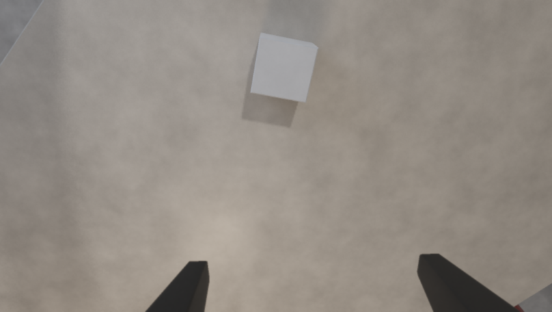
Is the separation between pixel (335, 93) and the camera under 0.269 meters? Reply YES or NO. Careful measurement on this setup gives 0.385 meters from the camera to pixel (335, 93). NO
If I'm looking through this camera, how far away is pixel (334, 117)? 0.396 meters.
